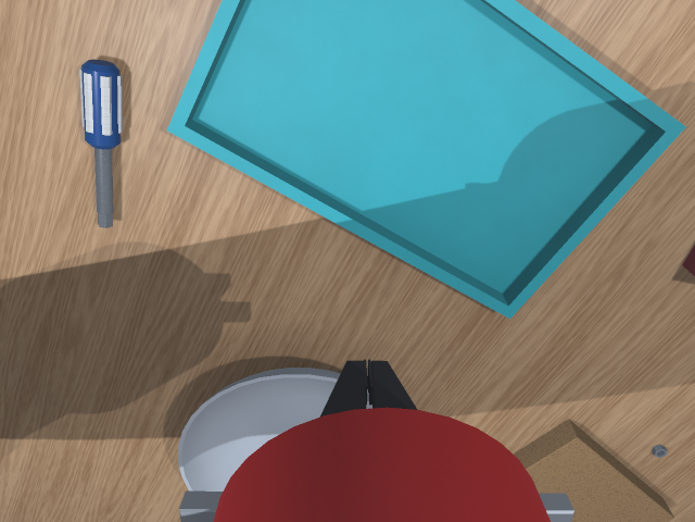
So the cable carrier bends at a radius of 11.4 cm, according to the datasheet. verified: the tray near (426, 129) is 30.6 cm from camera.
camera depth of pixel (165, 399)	41.9 cm
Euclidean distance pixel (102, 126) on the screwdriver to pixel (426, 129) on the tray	18.6 cm
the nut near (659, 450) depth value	42.9 cm
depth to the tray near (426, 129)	30.6 cm
